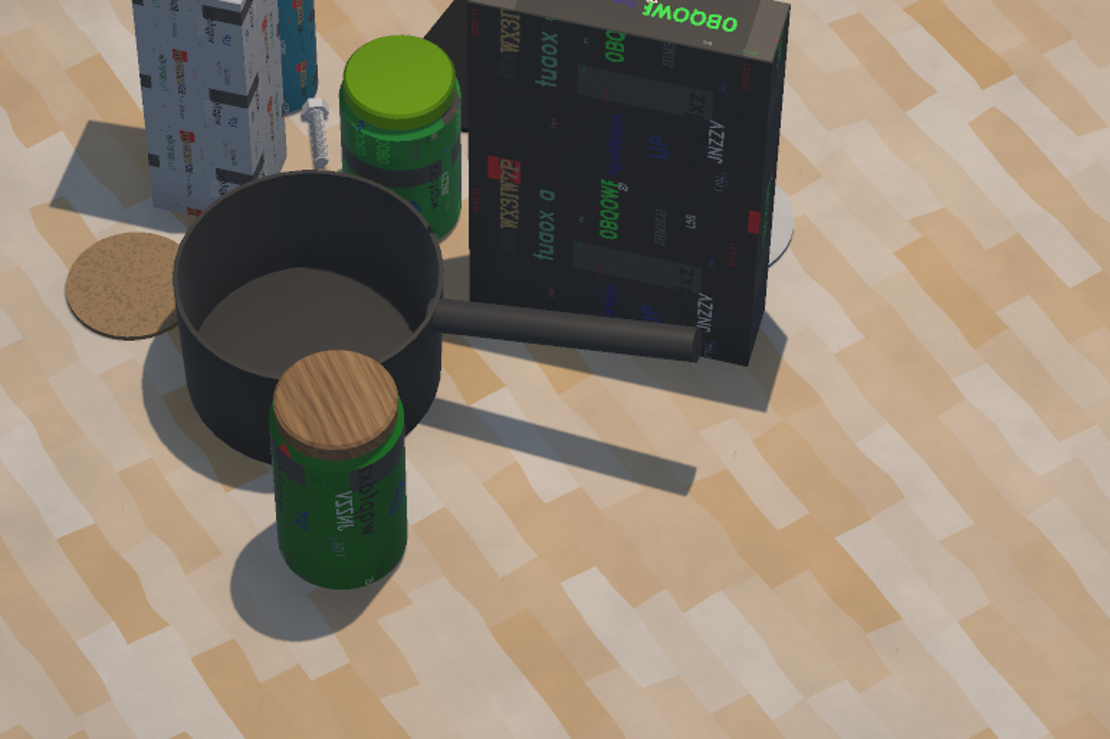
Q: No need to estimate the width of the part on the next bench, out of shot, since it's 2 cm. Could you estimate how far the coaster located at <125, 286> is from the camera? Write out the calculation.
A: True size ~ 6.9 cm
Endpoints: (66, 284), (171, 286)
Size in the image = sqrt((171 - 66)**2 + (286 - 284)**2) = 105 px
Focal length ~ 3900 px
Depth = focal length * true size / size in the image = 3900 * 6.9 / 105 = 256.3 cm
